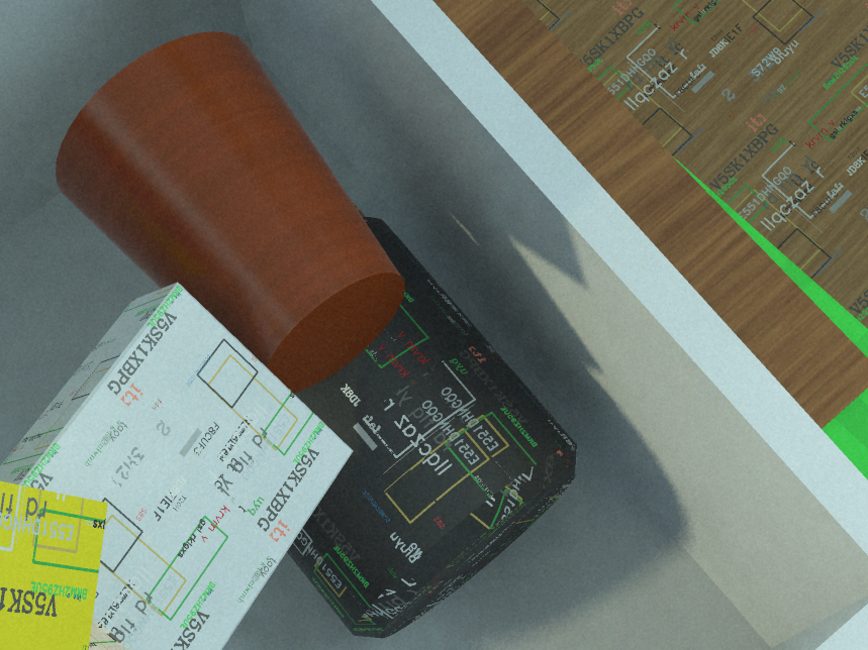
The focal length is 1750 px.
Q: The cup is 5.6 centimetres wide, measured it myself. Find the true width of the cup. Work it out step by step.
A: Real size = 5.6 cm (as stated)
So the width is 5.6 cm.
